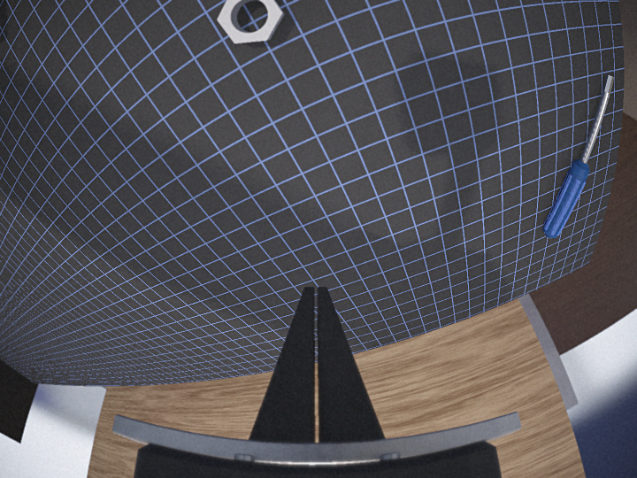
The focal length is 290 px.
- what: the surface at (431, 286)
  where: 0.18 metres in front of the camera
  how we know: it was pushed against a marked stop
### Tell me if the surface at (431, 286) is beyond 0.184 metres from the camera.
no

